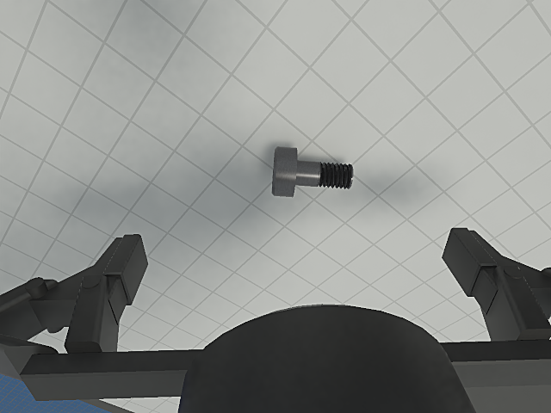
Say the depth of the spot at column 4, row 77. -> 0.152 meters
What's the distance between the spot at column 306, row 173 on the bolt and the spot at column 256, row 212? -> 0.045 meters
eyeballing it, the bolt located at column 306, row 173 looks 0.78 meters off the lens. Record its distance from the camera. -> 0.157 meters
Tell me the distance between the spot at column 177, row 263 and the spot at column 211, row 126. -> 0.092 meters
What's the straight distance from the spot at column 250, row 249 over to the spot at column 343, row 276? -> 0.061 meters
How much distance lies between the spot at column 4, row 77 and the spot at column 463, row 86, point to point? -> 0.197 meters
